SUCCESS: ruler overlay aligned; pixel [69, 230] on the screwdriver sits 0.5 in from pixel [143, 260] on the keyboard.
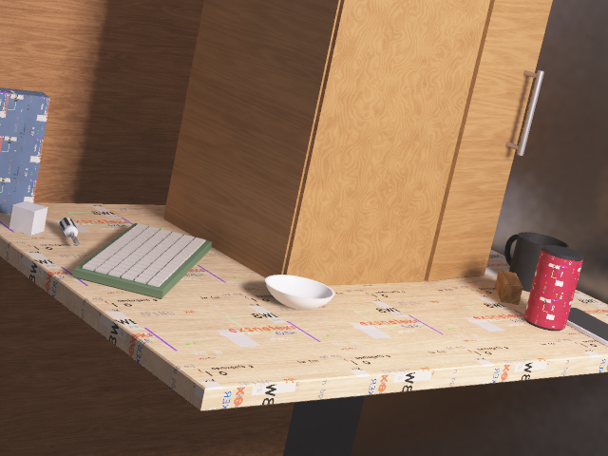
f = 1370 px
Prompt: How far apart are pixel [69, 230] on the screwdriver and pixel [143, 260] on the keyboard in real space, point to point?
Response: About 0.5 ft, going by the photo. Is 0.5 in a typo?

